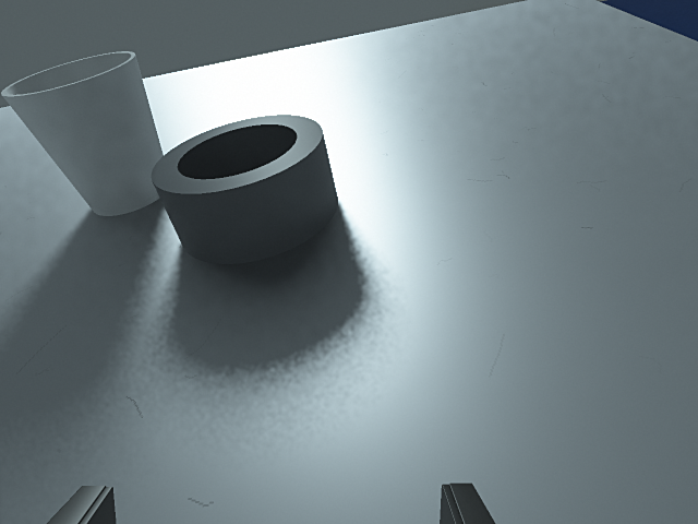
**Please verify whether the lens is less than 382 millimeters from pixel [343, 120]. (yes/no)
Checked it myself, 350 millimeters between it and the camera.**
yes

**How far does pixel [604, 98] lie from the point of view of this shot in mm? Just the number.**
298

